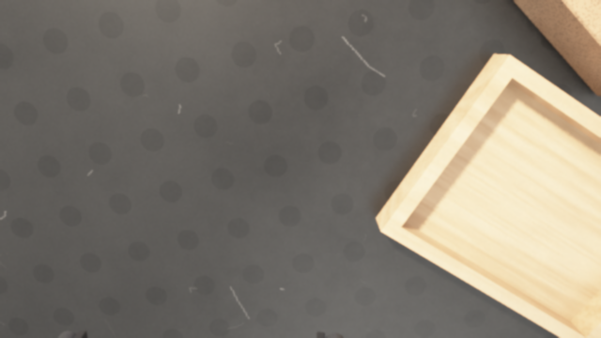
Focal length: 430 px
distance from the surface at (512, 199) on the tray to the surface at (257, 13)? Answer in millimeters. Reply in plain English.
Somewhere around 169mm.

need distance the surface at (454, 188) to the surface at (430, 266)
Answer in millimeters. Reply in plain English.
They're about 50mm apart.

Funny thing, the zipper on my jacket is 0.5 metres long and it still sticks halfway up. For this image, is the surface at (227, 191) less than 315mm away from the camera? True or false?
True

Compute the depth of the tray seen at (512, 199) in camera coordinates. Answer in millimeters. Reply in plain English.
237mm, roughly.

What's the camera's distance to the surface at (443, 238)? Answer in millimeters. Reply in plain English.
The camera is 245mm from the surface at (443, 238).

